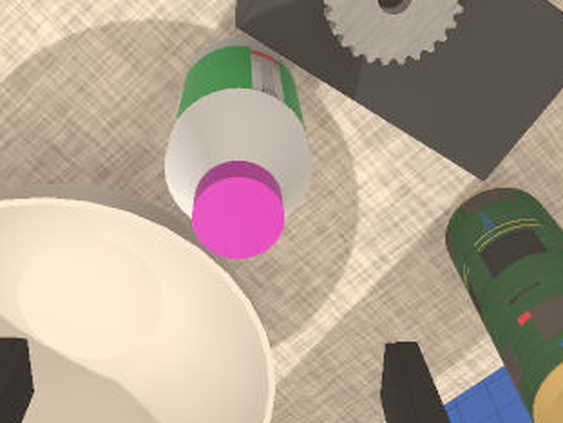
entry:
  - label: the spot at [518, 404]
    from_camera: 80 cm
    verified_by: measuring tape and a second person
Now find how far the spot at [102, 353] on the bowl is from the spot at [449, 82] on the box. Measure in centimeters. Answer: 24.5
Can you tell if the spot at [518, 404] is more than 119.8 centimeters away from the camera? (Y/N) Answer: N
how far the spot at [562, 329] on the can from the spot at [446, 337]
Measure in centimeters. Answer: 14.8
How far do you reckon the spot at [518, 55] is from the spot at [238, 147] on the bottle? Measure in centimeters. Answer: 12.3
